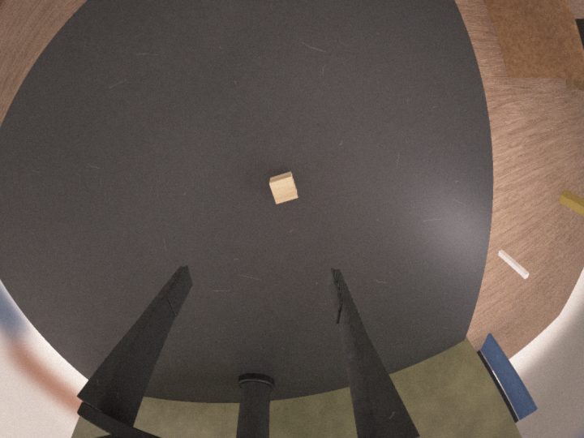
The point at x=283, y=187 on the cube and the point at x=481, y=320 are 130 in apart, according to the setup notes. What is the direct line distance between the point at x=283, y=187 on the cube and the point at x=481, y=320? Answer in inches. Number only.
130
